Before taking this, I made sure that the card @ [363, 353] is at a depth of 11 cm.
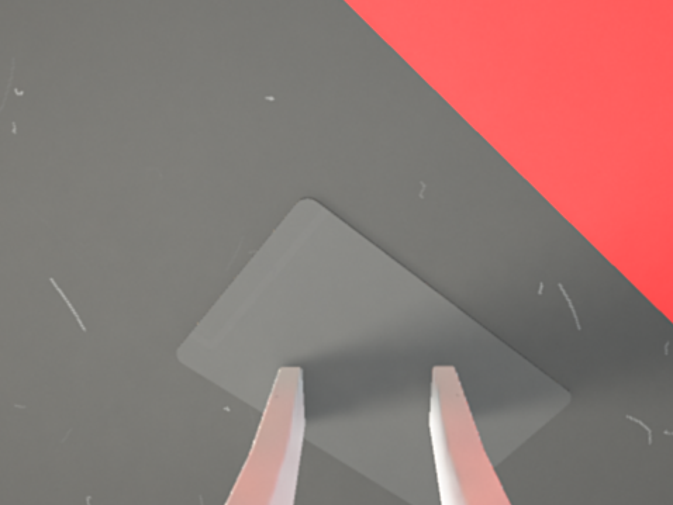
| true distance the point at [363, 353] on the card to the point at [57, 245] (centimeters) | 6 |
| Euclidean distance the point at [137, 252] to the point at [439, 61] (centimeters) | 6 |
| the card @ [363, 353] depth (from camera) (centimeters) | 11 |
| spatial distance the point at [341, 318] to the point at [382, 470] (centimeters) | 4 |
